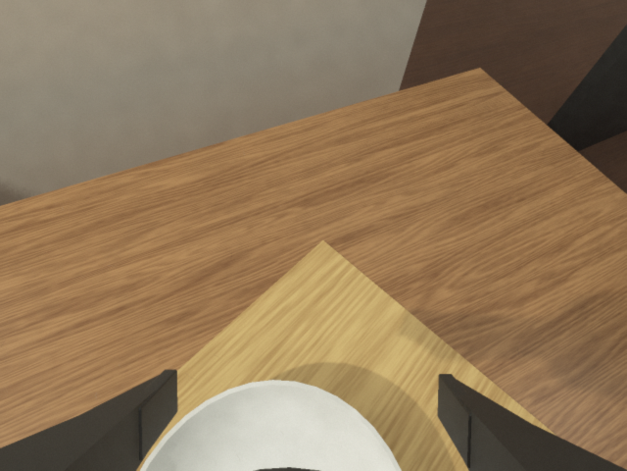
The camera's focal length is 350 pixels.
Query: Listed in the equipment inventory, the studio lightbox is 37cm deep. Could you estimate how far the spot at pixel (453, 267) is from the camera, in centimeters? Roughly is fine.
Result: 34
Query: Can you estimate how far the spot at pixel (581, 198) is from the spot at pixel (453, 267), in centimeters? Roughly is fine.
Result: 19
